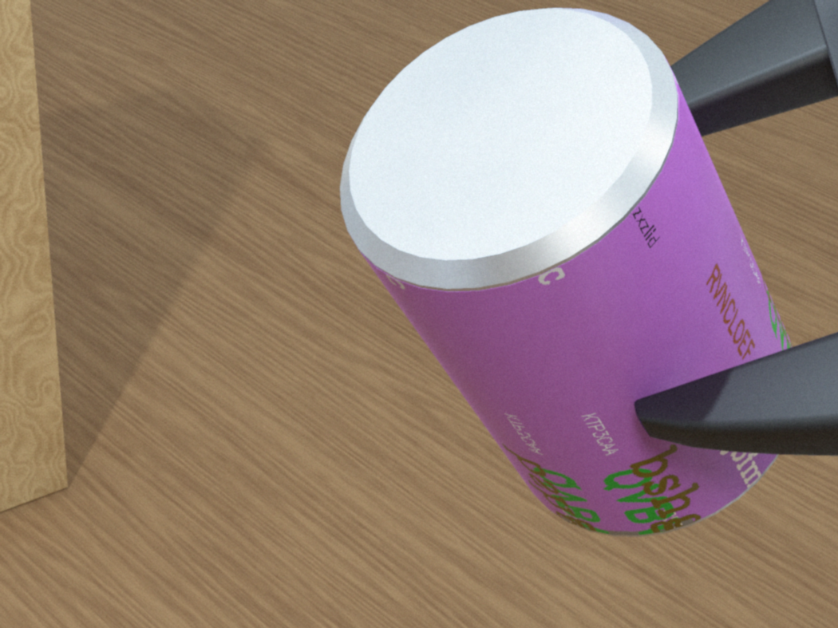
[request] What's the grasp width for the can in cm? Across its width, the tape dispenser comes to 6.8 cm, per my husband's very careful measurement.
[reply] 7.1
